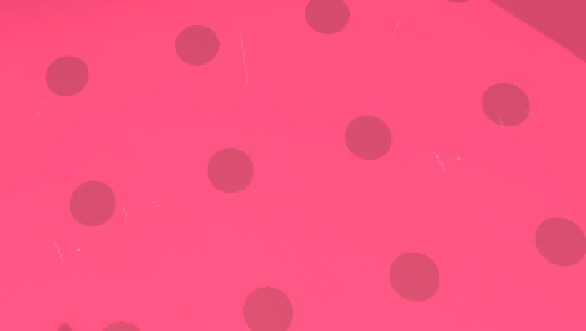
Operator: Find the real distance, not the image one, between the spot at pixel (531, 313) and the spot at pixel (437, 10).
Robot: Roughly 12.4 cm.
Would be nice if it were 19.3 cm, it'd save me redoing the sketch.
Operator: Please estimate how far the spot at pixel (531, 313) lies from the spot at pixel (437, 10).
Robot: Roughly 12.4 cm.
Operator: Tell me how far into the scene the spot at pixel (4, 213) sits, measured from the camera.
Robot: Roughly 33.3 cm.
